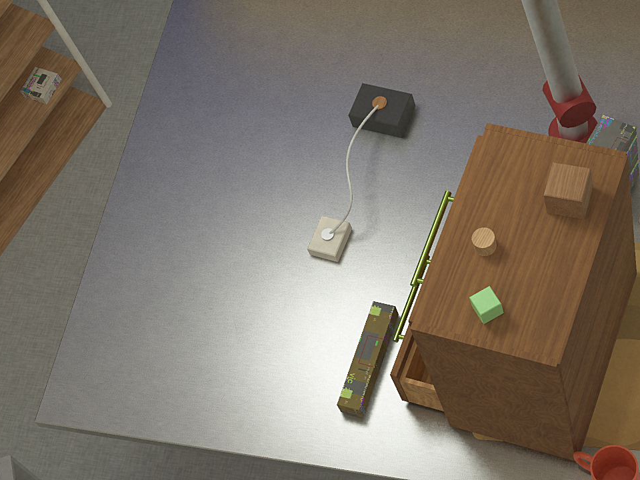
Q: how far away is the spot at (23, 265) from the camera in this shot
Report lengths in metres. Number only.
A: 3.94
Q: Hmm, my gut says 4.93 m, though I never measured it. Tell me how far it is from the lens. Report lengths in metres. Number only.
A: 3.94
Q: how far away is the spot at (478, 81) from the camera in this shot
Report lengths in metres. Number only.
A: 2.79
